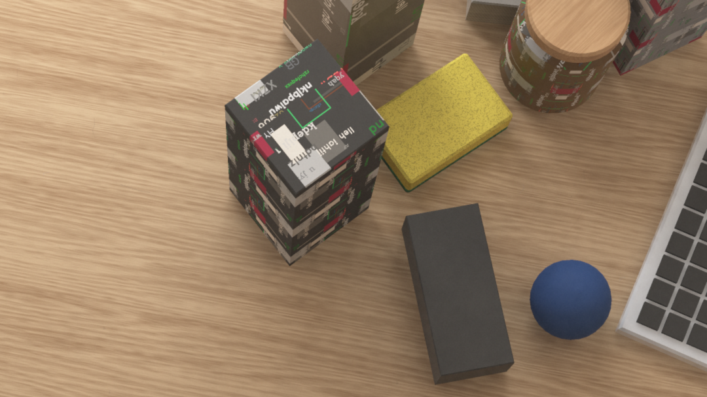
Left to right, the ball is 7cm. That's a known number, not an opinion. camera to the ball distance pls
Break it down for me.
True size = 7.0 cm (your figure)
Edge pixels: (542, 271), (599, 327)
Size in the image = √((599 - 542)² + (327 - 271)²) = 80 px
Focal length ≈ 1590 px
Distance from the camera = focal length × true size / size in the image = 1590 × 7.0 / 80 = 139.1 cm
